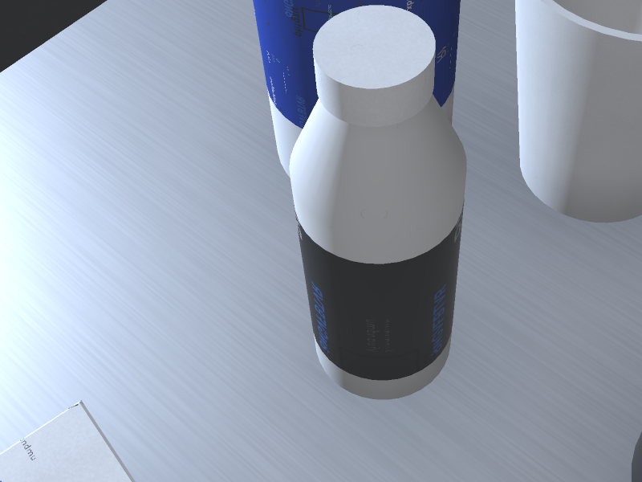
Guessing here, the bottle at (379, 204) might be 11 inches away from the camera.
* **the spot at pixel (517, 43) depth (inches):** 13
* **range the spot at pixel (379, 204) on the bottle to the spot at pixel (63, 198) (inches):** 8
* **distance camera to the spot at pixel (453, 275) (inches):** 11
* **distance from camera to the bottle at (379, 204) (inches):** 9
